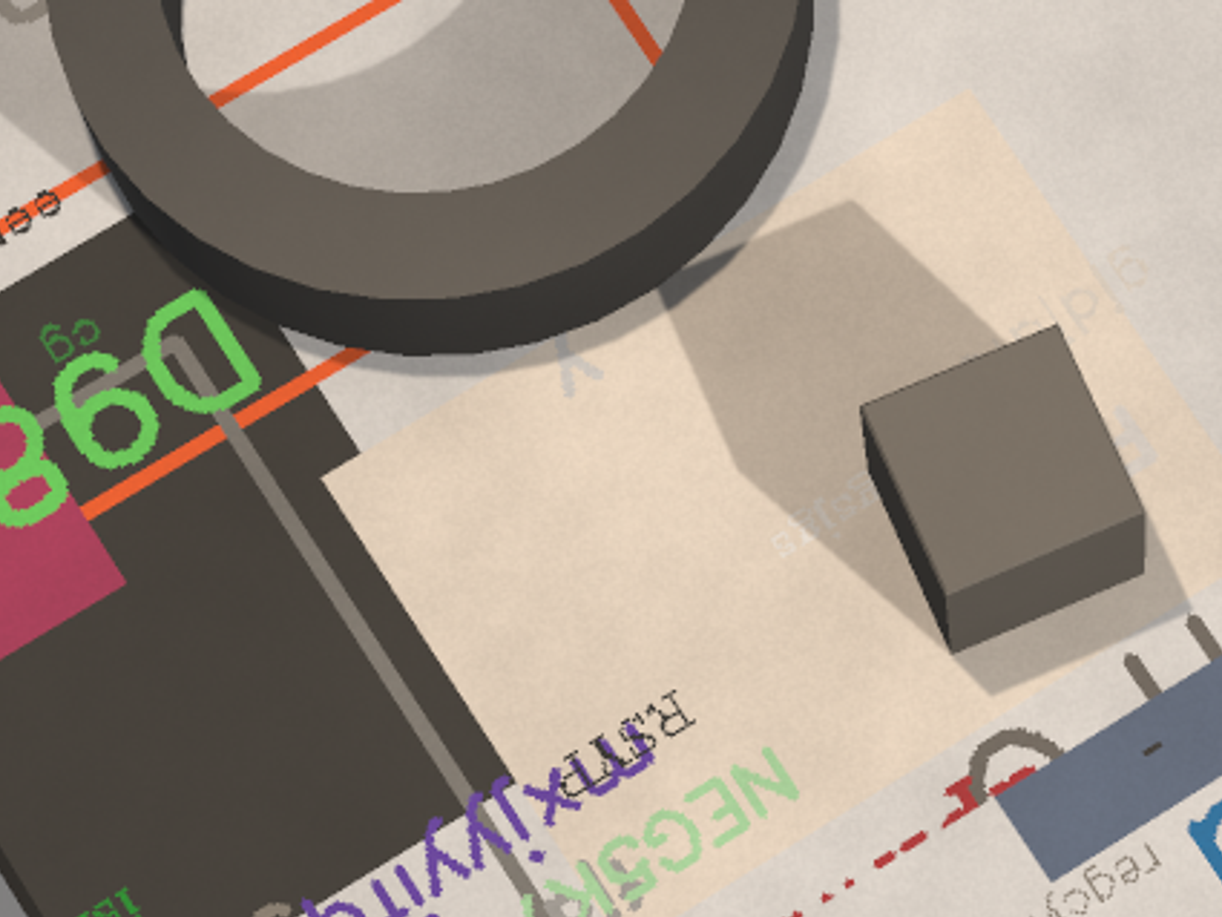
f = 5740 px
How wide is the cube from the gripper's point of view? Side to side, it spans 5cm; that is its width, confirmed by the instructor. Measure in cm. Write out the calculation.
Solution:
Physical size = 5.0 cm, as given
Answer: 5.0 cm
